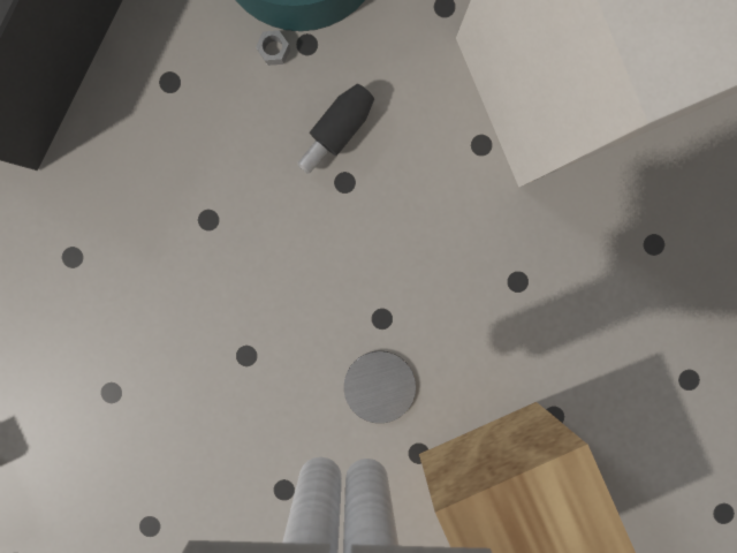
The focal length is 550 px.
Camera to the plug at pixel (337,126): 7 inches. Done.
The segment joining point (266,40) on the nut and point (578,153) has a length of 4.4 inches.
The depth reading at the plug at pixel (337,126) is 7 inches.
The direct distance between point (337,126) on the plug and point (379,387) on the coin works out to 3.5 inches.
